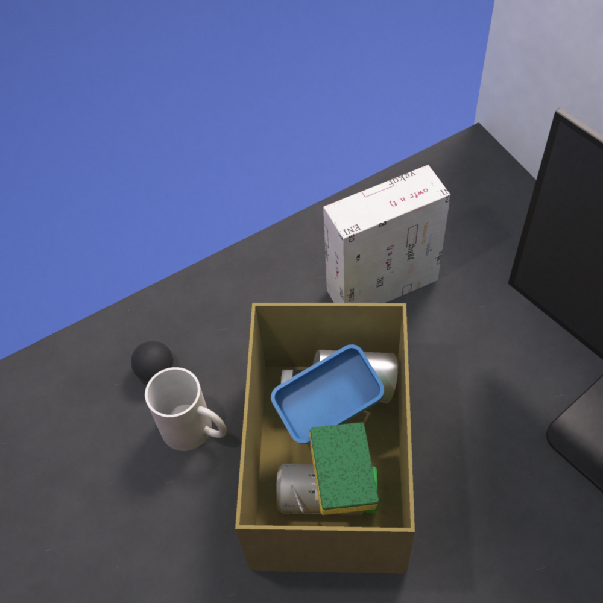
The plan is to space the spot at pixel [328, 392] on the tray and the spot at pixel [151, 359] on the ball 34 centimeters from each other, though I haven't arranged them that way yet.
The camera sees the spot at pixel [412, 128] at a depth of 255 centimeters.
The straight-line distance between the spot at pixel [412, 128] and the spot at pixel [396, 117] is 7 centimeters.
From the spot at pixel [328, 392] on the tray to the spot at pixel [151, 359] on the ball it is 27 centimeters.
